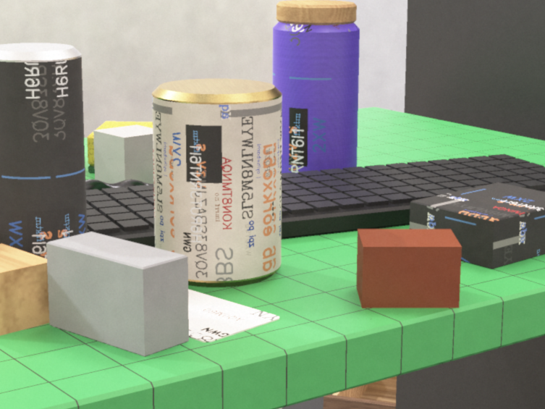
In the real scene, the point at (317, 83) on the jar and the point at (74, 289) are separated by 38.4 cm, point to point.
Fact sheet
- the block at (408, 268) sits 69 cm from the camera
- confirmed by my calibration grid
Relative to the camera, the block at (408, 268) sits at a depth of 69 cm.
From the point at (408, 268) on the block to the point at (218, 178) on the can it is 11.9 cm.
